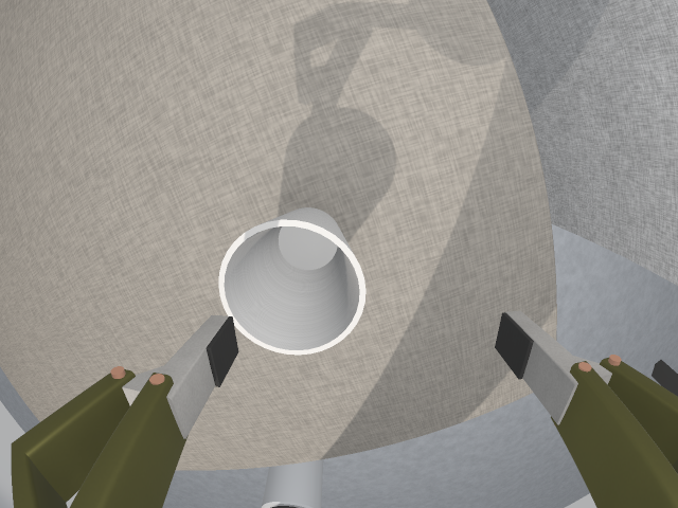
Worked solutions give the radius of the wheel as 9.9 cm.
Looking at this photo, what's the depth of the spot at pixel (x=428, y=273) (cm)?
24.3 cm
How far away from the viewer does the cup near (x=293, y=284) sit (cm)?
21.6 cm
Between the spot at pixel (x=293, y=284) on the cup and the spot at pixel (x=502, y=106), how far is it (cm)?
20.8 cm
